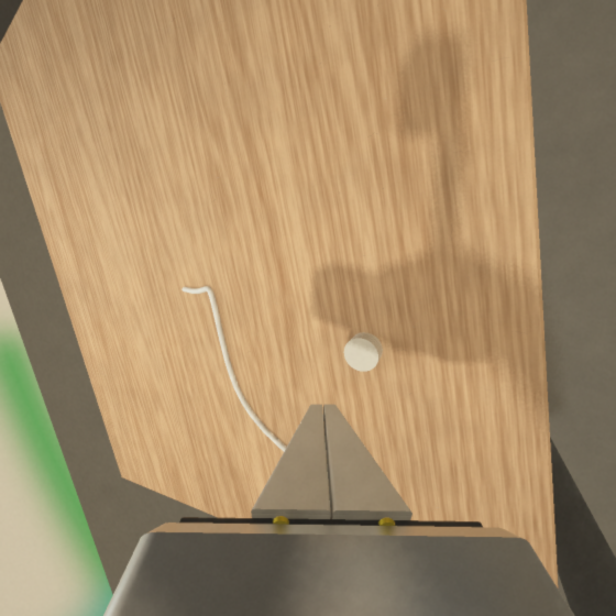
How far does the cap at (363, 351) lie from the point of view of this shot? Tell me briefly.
The cap at (363, 351) sits about 0.208 m away.

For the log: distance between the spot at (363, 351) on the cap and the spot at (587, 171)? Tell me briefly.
Around 1.012 m.

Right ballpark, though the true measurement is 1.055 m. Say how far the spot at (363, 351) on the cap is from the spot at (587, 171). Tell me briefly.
From what you told me, 1.055 m.

